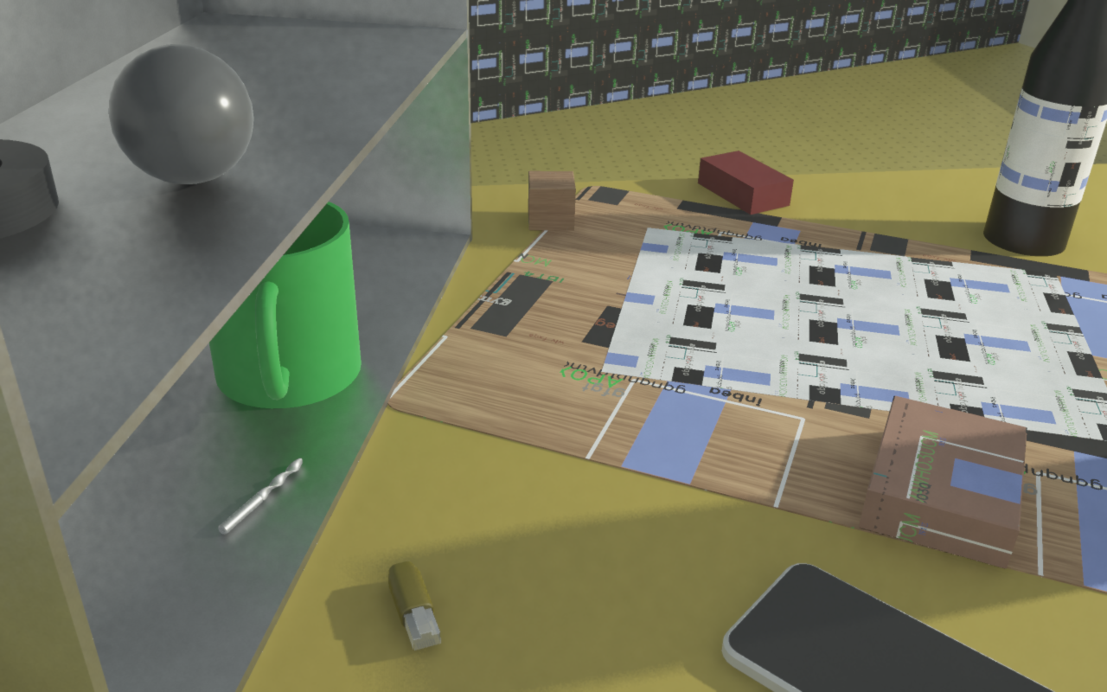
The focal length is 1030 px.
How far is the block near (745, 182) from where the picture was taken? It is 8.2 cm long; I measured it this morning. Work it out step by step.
Actual size = 8.2 cm, as given
Edge pixels: (701, 159), (788, 205)
Apparent size = √((788 − 701)² + (205 − 159)²) = 98 px
Distance from the camera = focal length × actual size / apparent size = 1030 × 8.2 / 98 = 86.2 cm
